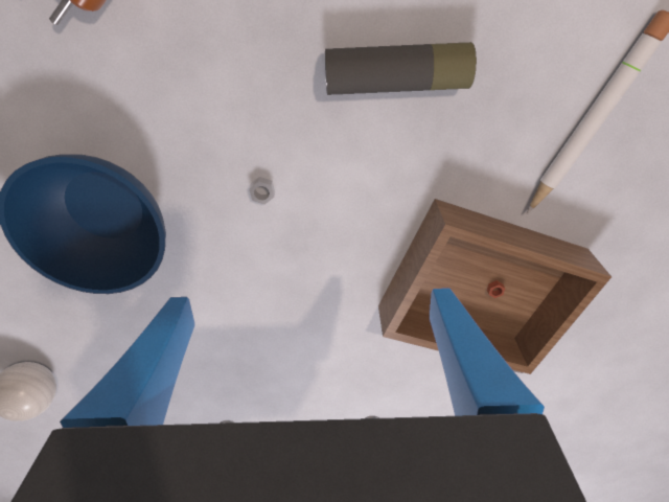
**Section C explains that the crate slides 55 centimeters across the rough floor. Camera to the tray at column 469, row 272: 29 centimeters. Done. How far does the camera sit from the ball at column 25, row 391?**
30.2 centimeters

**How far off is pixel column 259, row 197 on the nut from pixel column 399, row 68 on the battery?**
9.9 centimeters

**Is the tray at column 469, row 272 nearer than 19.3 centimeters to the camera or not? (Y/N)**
N

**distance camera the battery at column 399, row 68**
20.8 centimeters

